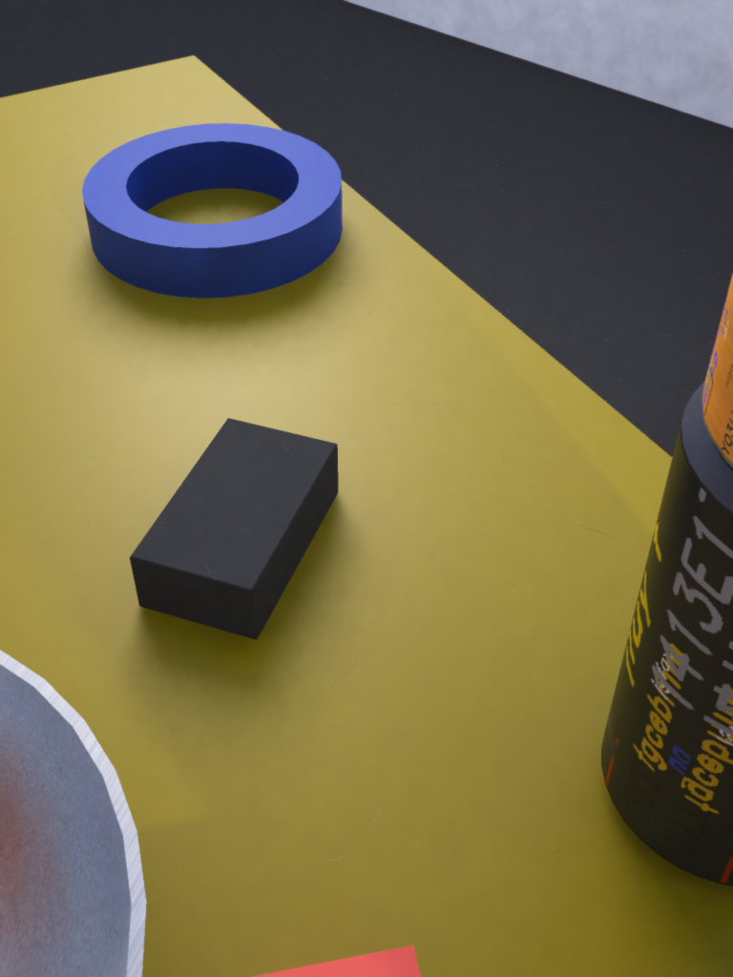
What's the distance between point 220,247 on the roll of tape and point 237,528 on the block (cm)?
Approximately 16.1 centimeters.
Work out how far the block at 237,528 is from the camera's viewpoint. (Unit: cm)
Approximately 34.5 centimeters.
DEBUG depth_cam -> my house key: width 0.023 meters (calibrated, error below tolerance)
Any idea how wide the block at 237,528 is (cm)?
Approximately 4.4 centimeters.
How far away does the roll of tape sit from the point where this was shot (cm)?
Approximately 46.1 centimeters.
